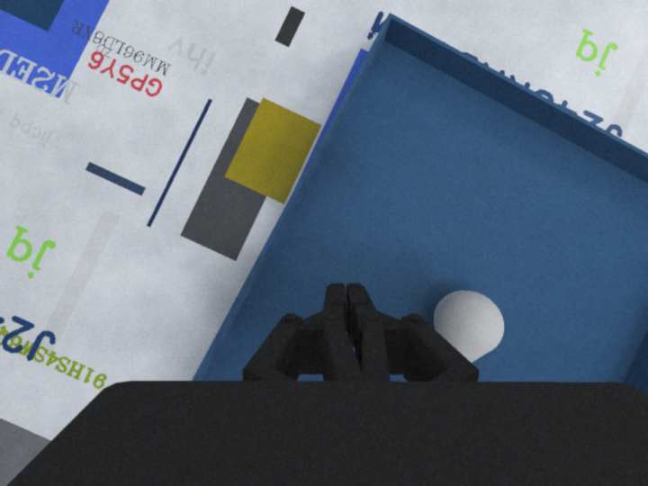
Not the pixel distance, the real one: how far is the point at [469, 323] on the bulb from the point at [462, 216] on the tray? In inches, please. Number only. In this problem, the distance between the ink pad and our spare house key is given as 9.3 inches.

2.7

